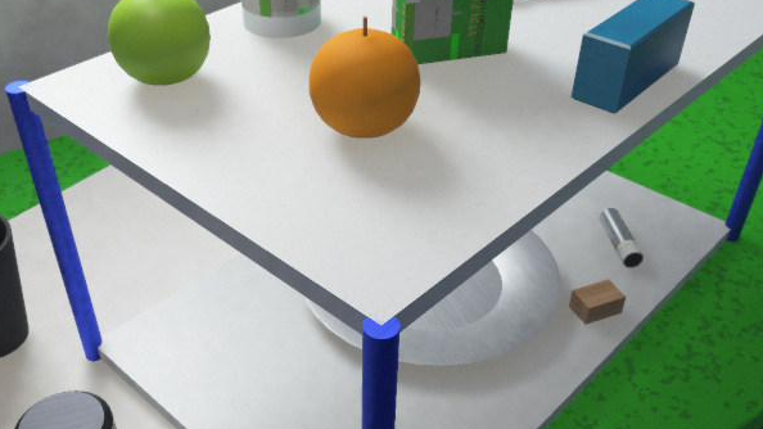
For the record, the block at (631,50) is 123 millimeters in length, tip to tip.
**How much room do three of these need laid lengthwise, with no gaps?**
369 millimeters

